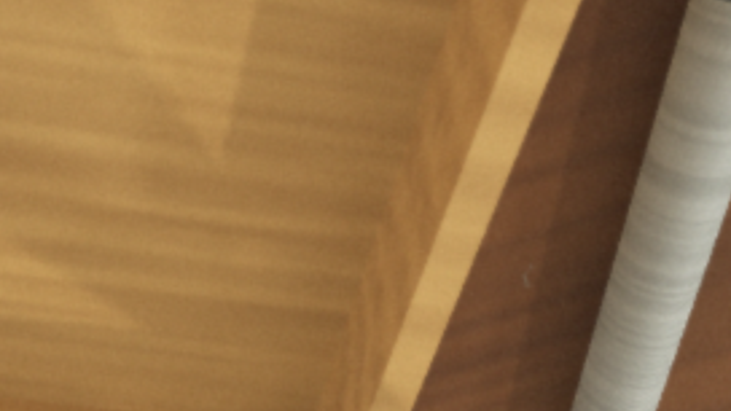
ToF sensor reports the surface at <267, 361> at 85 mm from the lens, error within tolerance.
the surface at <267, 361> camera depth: 85 mm
